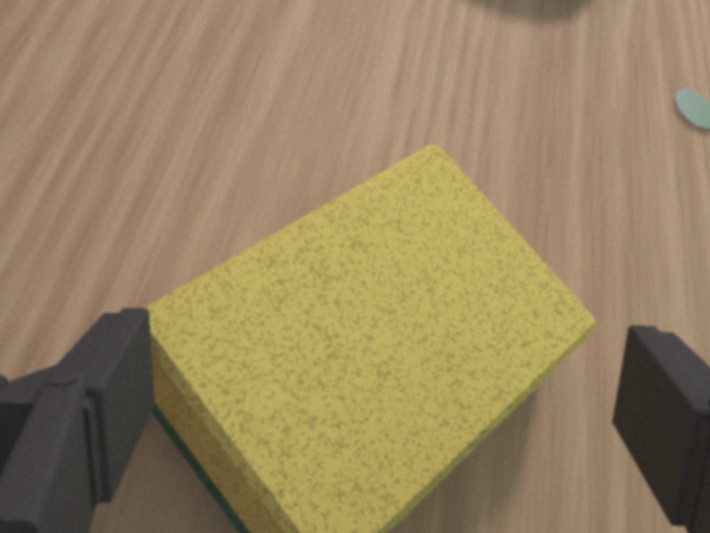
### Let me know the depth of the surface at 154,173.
about 9 inches

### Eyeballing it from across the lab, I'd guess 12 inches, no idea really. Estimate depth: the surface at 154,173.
about 9 inches

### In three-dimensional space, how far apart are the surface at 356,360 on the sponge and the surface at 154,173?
about 3 inches

